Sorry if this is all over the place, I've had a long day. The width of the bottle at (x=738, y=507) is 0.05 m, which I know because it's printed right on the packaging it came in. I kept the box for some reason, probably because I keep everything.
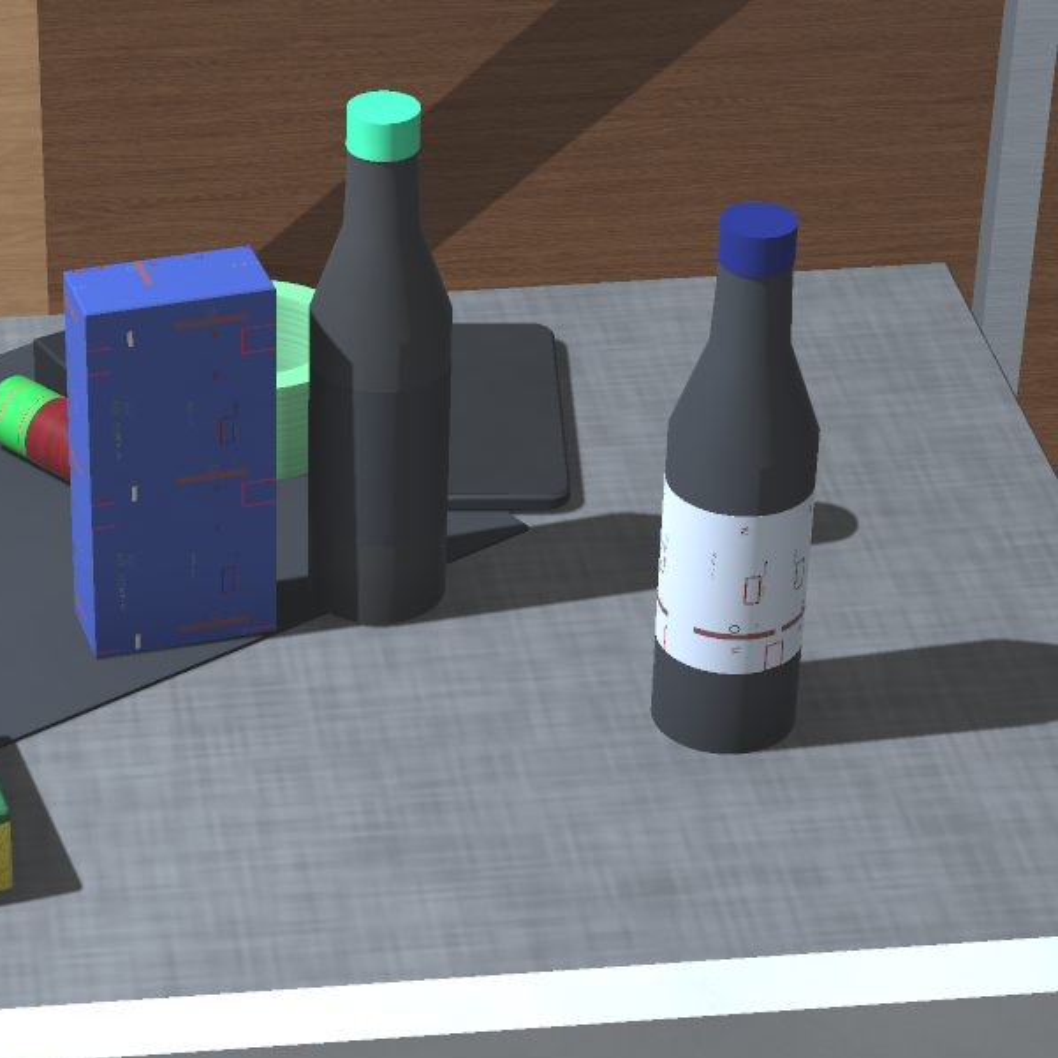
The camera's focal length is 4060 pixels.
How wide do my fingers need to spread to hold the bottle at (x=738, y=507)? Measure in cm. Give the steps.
Actual size: about 5.0 cm (given)
No estimate is needed, so the answer is 5.0 cm.
